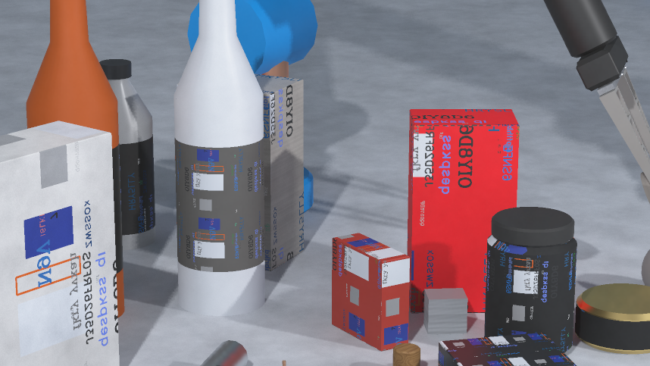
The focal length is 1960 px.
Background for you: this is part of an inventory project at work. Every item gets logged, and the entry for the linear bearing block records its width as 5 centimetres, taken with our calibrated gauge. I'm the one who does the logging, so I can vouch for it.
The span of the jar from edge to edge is 7 centimetres.
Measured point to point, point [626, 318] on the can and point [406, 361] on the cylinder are 19 centimetres apart.
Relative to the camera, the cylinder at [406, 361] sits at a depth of 155 centimetres.
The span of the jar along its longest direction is 10 centimetres.
